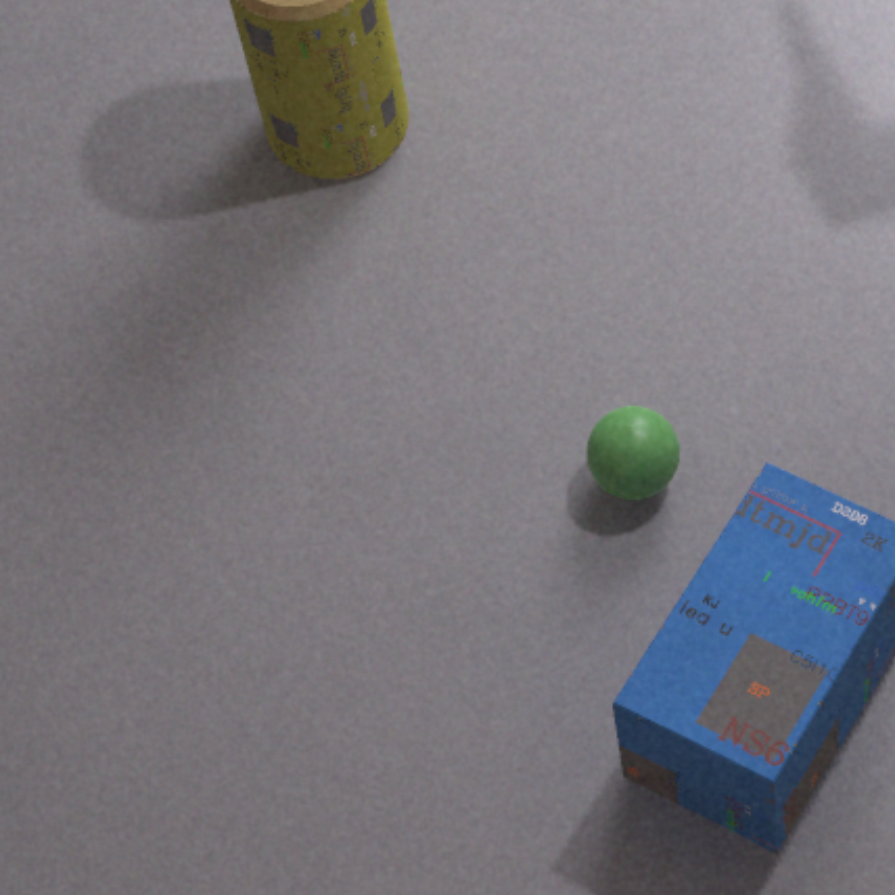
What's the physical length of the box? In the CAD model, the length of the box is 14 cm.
14 cm
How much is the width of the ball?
3.9 cm
